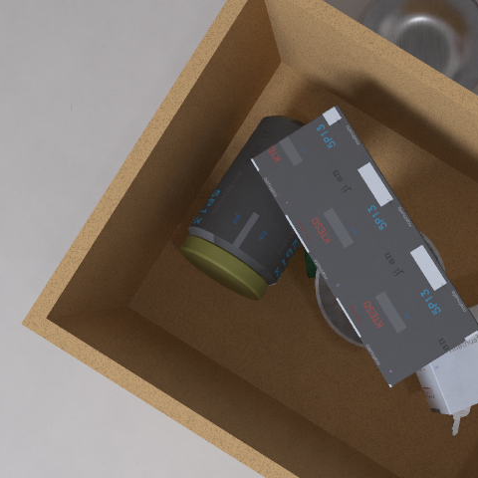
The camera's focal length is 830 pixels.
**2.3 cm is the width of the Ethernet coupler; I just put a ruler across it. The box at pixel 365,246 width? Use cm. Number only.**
7.4

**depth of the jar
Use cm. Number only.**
66.7

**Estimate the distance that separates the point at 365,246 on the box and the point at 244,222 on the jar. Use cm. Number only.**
12.7

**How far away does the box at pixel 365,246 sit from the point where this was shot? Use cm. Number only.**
58.5

